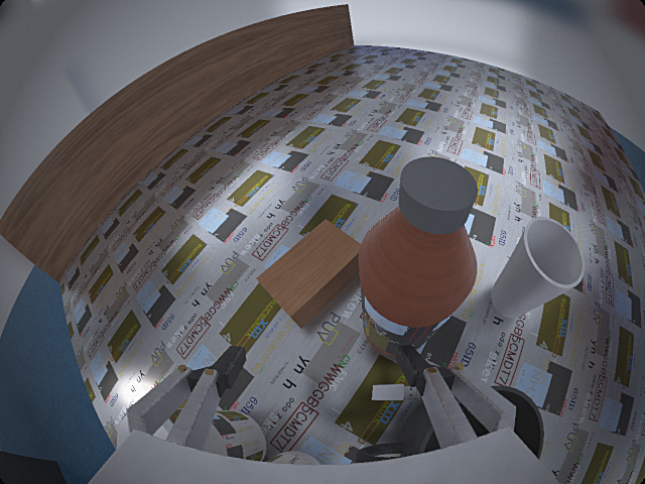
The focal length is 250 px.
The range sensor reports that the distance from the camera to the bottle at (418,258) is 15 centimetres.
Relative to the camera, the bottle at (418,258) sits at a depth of 15 centimetres.
